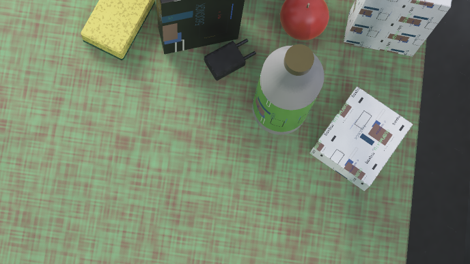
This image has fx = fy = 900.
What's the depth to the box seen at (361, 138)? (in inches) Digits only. 42
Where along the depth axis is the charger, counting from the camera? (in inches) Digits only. 43.4
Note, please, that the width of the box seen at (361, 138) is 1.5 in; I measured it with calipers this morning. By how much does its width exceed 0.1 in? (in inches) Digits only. 1.4
